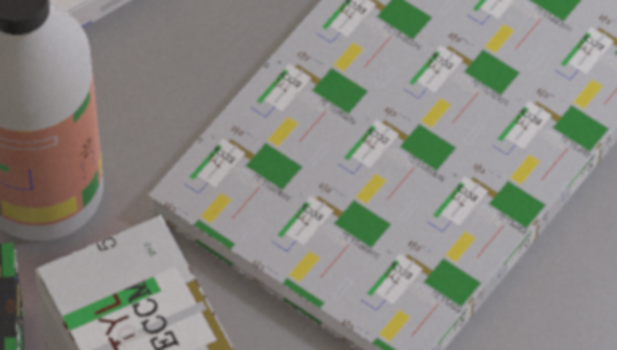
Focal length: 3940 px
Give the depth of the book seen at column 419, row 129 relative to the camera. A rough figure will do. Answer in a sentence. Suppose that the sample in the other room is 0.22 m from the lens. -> I'd estimate 2 m.
